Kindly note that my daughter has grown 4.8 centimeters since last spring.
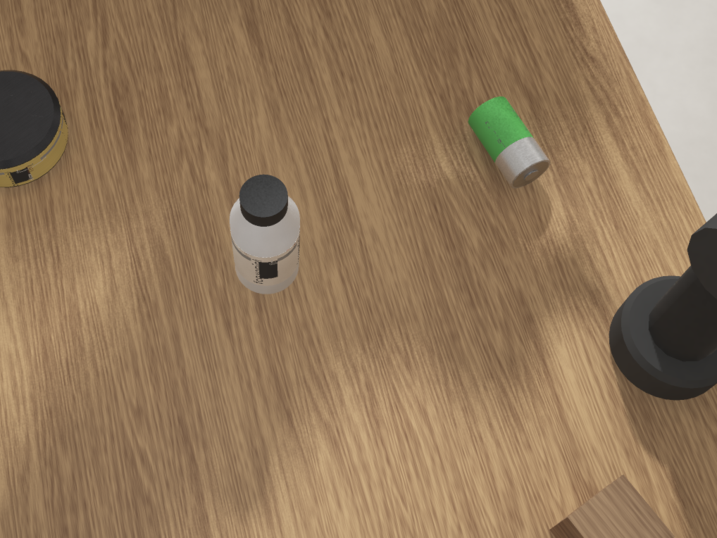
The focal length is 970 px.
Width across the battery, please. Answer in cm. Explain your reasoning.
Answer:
Distance from the camera ≈ 70.7 cm
Opposite edges: (490, 154), (527, 129)
Apparent size = √((527 − 490)² + (154 − 129)²) = 45 px
Actual size = distance from the camera × apparent size / focal length = 70.7 × 45 / 970 = 3.3 cm
